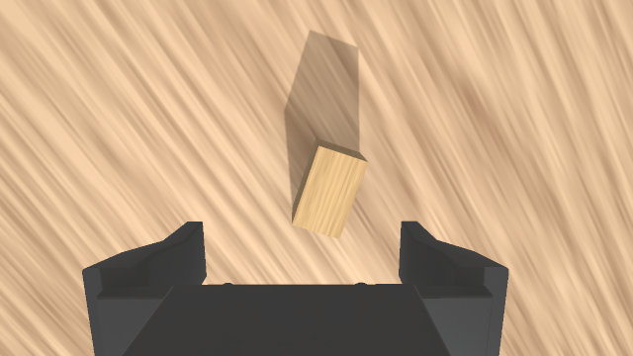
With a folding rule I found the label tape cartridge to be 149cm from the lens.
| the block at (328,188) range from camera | 20cm |
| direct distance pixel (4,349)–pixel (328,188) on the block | 24cm |
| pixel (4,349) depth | 25cm |
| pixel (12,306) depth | 24cm |
